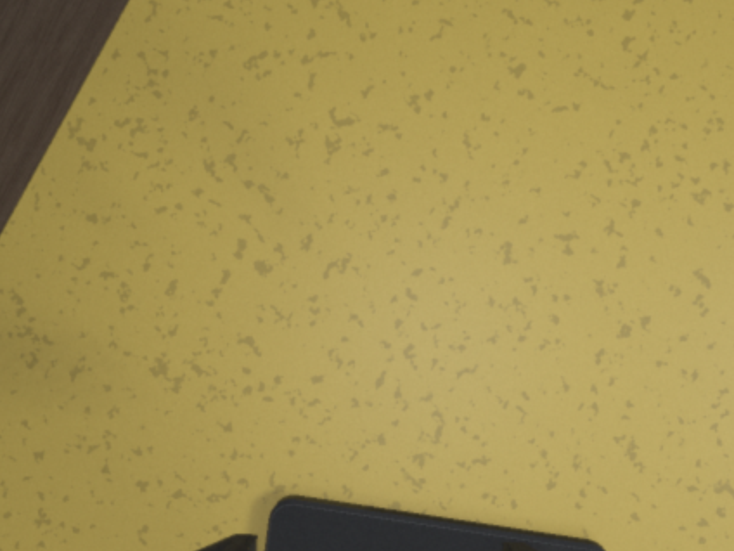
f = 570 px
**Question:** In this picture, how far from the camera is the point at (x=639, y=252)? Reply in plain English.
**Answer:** 23.9 centimeters, roughly.

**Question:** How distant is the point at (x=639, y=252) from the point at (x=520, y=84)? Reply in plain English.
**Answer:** About 8.9 centimeters, straight-line.

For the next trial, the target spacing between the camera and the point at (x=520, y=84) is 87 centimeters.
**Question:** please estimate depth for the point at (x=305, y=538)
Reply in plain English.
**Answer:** That's 24.9 centimeters.

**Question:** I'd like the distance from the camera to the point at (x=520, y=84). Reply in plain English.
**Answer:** Looks like 24.5 centimeters.

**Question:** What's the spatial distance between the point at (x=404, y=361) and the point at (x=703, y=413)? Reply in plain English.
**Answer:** Somewhere around 13.1 centimeters.

